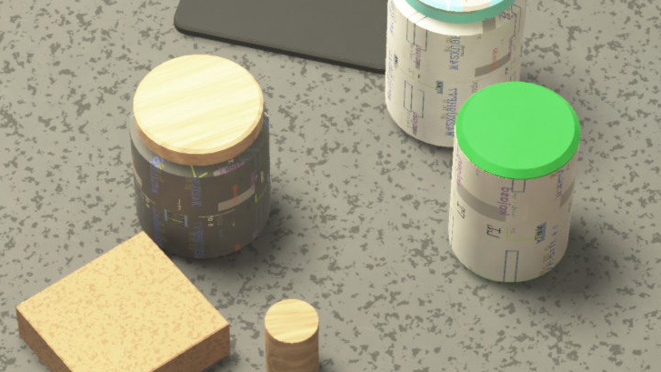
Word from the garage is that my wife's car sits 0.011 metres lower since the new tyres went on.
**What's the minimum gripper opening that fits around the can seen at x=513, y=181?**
0.07 metres

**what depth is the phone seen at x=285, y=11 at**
1.83 metres

